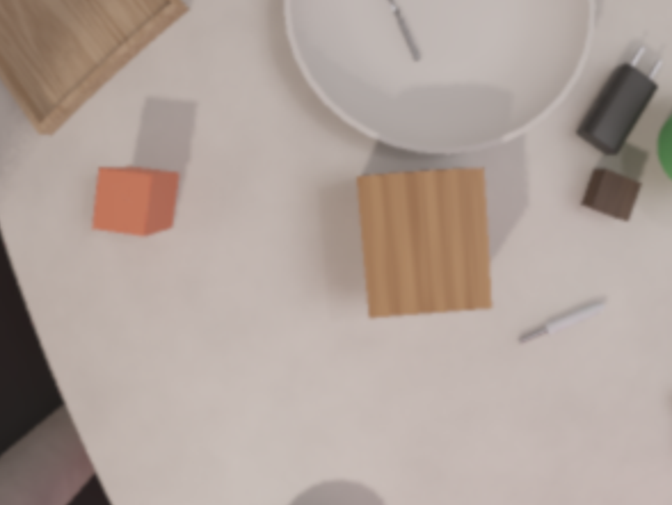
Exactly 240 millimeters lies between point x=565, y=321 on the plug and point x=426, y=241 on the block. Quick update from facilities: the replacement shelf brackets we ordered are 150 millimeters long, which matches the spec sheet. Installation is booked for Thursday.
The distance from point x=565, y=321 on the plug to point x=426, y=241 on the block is 240 millimeters.
